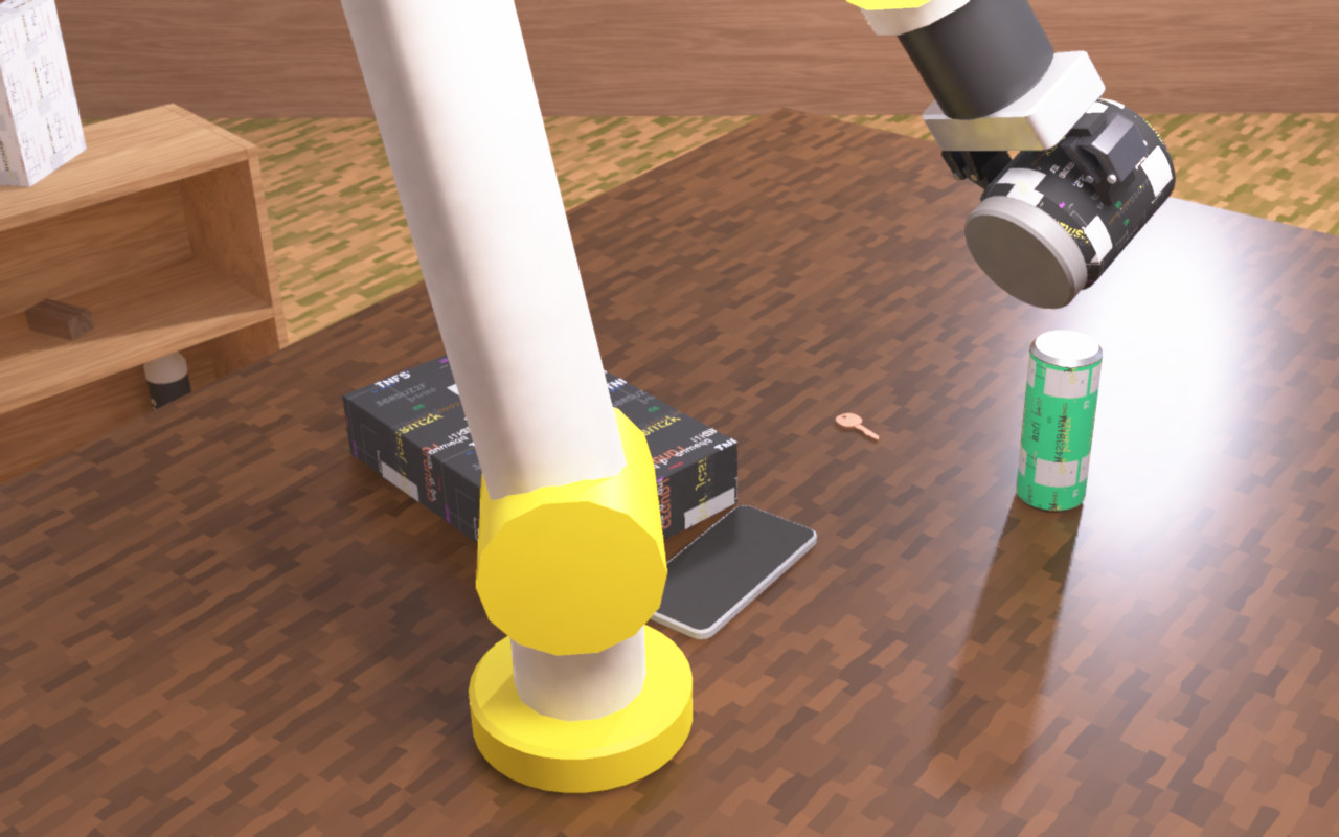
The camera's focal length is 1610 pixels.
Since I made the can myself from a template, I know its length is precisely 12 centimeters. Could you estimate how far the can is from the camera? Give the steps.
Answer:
Actual size ~ 12.0 cm (given)
Edge pixels: (1046, 510), (1068, 332)
Apparent size = sqrt((1068 - 1046)**2 + (510 - 332)**2) = 179 px
Distance = focal length * actual size / apparent size = 1610 * 12.0 / 179 = 107.9 cm
